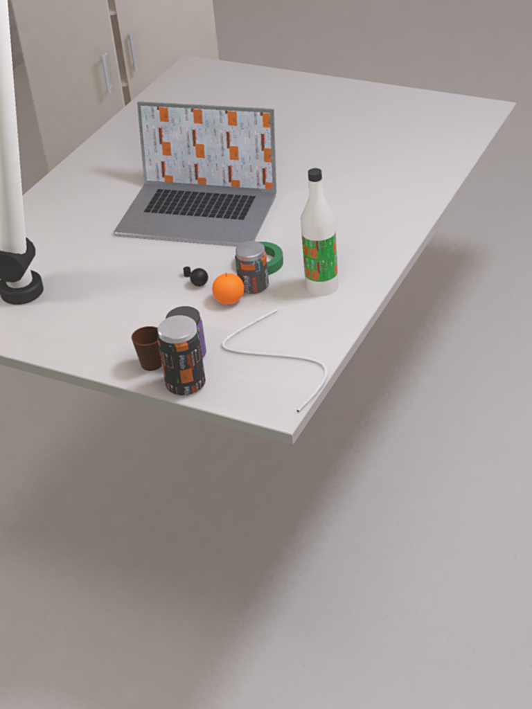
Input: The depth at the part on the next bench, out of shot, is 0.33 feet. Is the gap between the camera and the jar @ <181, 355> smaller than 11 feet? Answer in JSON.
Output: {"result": true}
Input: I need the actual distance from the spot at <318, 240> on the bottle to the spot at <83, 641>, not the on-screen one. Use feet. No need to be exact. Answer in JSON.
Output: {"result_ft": 4}
